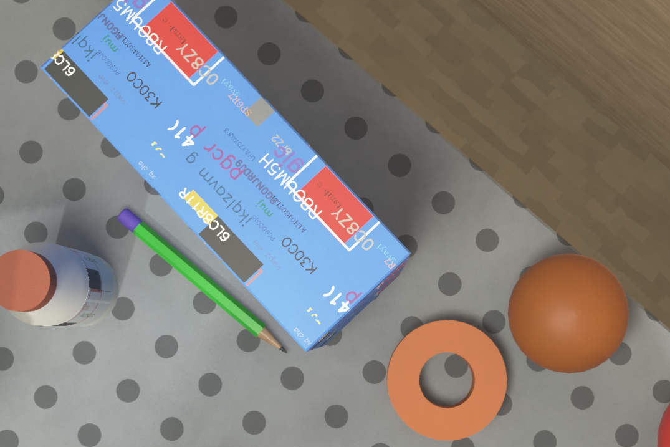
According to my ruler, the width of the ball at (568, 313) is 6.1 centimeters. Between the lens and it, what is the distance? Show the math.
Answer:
True size ~ 6.1 cm (your figure)
Opposite edges: (526, 271), (610, 355)
Apparent size = sqrt((610 - 526)**2 + (355 - 271)**2) = 119 px
Focal length ~ 1190 px
Depth = focal length * true size / apparent size = 1190 * 6.1 / 119 = 61.0 cm
